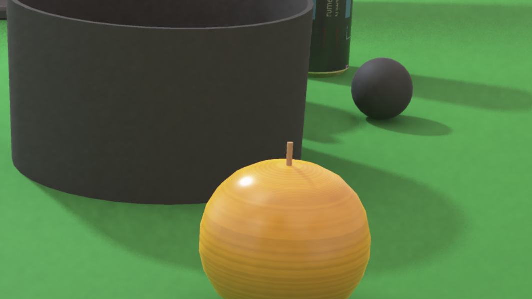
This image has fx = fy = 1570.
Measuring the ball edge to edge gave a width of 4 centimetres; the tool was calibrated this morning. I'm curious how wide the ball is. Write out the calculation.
Actual span ≈ 4.0 cm (given)
There's nothing to calculate: the width is 4.0 cm.
